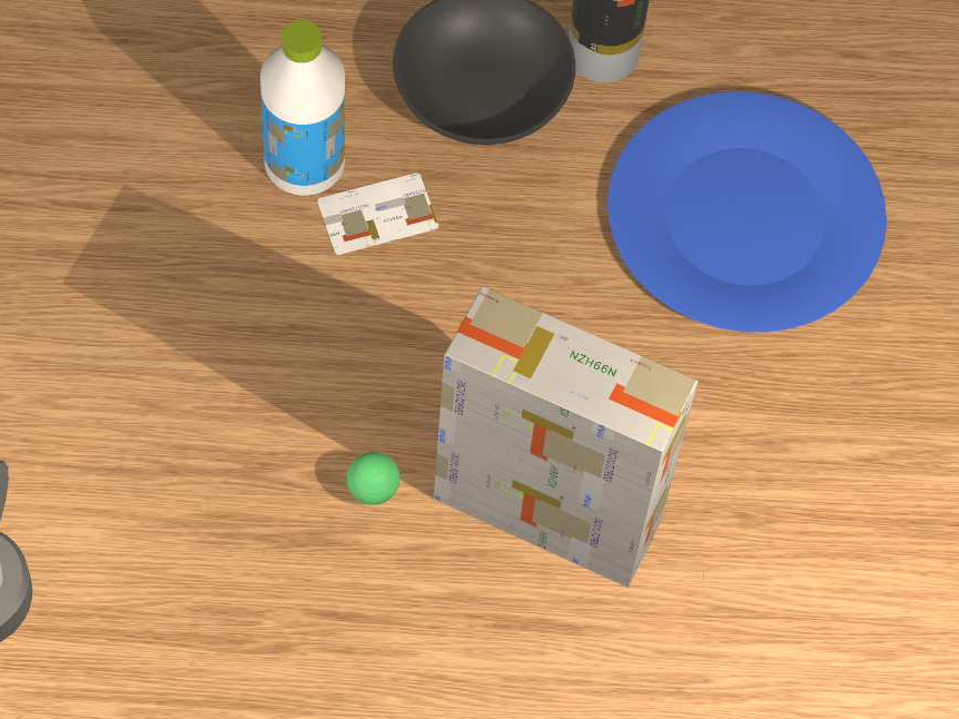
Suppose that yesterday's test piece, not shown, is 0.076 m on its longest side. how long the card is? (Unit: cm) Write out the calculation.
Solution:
Depth ≈ 213.1 cm
Edges: (326, 227), (428, 200)
Span in the image = √((428 − 326)² + (227 − 200)²) = 106 px
Focal length ≈ 2680 px
Actual span = depth × span in the image ÷ focal length = 213.1 × 106 ÷ 2680 = 8.4 cm
